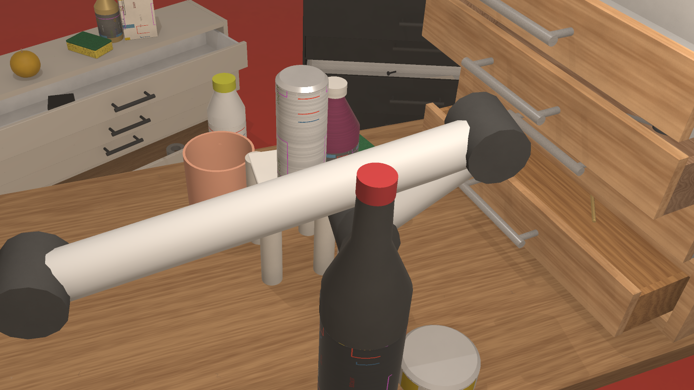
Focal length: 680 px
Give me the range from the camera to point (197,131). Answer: Estimated at 227.8 cm.
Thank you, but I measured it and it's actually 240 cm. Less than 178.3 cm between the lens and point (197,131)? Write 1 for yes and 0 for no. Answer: 0
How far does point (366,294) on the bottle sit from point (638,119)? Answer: It comes to 44.1 cm.
